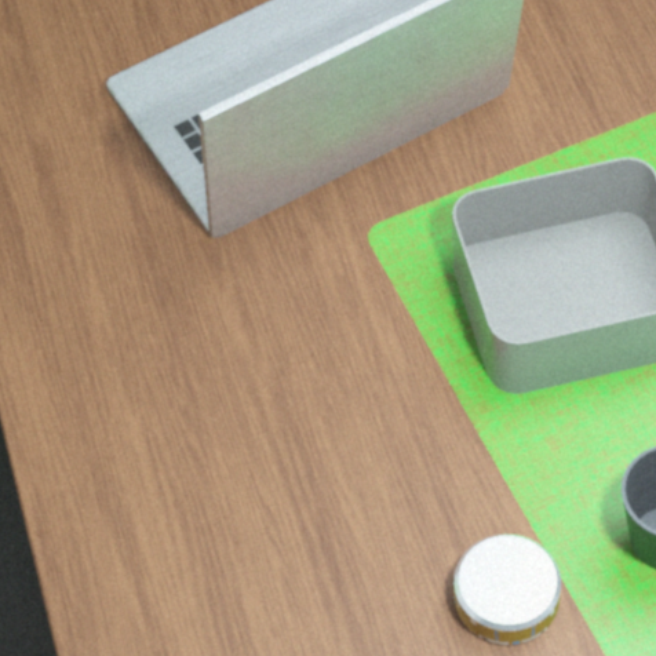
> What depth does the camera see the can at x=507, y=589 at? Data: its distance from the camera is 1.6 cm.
1.6 cm can't be right. It looks like about 1.61 m.
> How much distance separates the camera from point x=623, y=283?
The camera is 1.8 m from point x=623, y=283.
